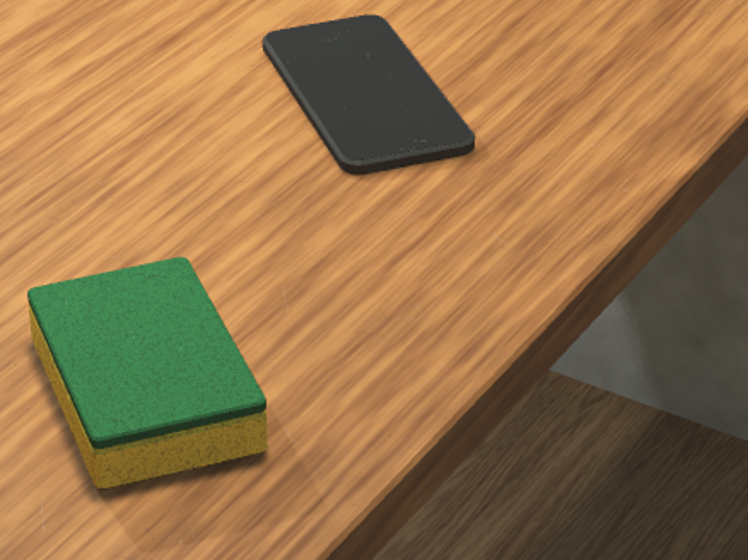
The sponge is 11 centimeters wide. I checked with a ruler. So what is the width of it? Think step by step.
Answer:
True size ≈ 11.0 cm (given)
No estimate is needed, so the answer is 11.0 cm.
